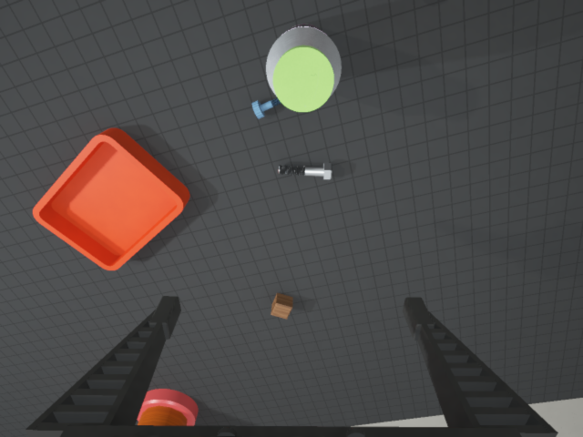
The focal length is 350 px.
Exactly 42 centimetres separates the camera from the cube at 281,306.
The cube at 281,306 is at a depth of 42 centimetres.
